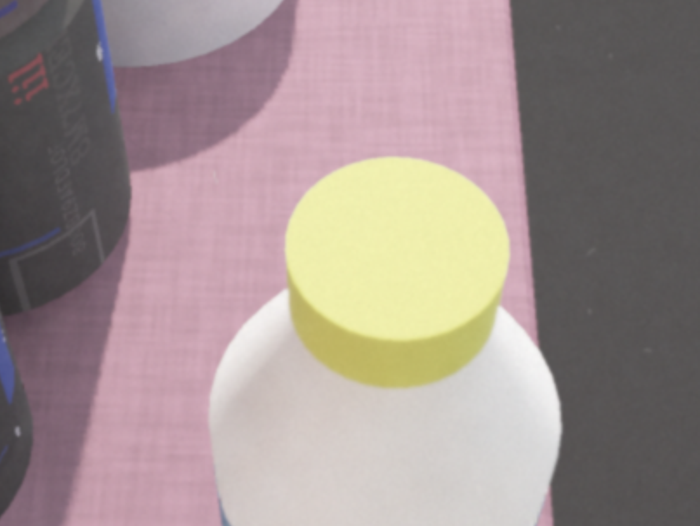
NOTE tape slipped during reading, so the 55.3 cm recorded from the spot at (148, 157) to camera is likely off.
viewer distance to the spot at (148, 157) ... 40.4 cm
